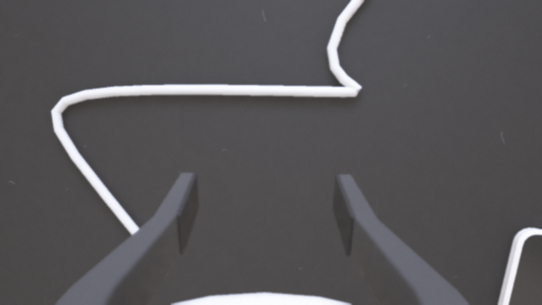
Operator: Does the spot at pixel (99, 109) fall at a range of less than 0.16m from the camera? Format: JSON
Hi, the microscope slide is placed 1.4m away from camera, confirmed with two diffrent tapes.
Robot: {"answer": false}
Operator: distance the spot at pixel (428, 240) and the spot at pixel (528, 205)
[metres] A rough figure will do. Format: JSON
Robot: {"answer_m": 0.06}
